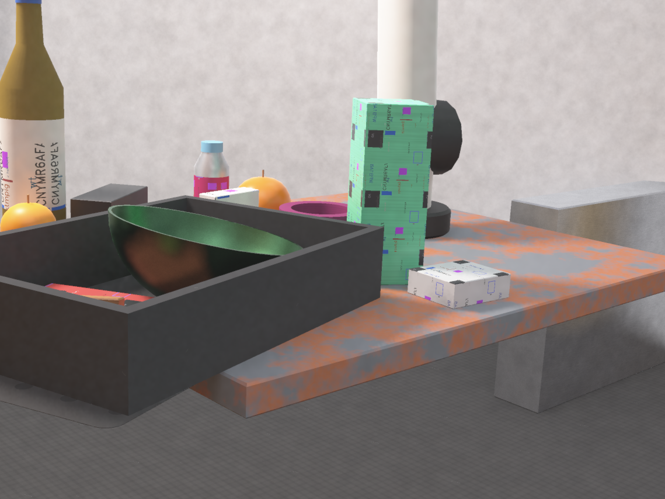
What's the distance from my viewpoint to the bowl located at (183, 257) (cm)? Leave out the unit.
80.8
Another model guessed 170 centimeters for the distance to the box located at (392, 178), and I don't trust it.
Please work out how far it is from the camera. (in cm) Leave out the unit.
100
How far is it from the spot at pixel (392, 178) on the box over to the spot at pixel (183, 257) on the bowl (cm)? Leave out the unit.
28.3
